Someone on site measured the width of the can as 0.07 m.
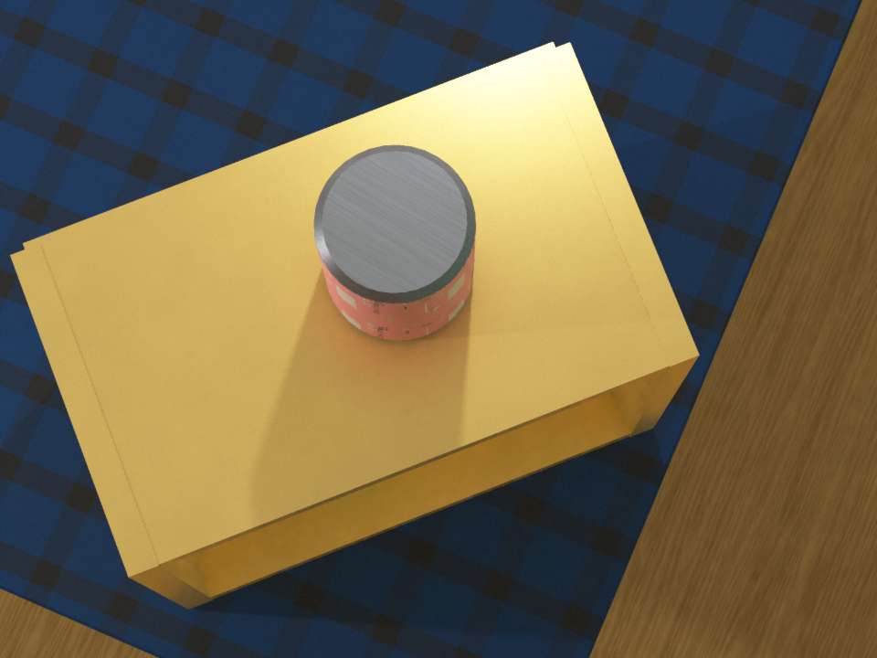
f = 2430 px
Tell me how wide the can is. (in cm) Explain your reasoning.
Real span ≈ 7.0 cm (given)
No estimate is needed, so the answer is 7.0 cm.
